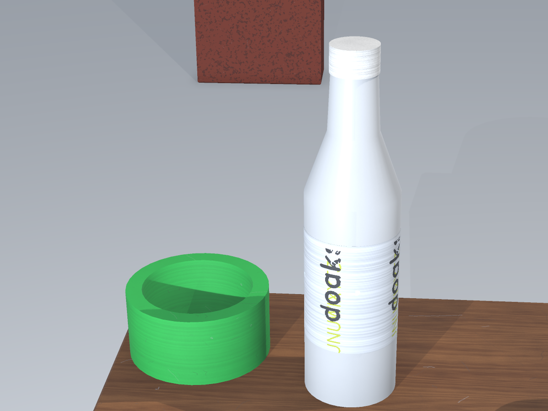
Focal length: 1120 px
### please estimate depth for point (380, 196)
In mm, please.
~660 mm

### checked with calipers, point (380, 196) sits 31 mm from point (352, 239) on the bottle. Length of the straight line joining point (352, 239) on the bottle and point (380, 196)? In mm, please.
31 mm

